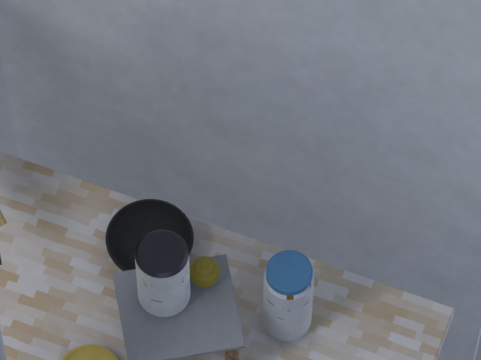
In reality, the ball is 4 centimeters wide.
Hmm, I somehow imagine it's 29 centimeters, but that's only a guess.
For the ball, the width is 4 centimeters.
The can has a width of 6 centimeters.
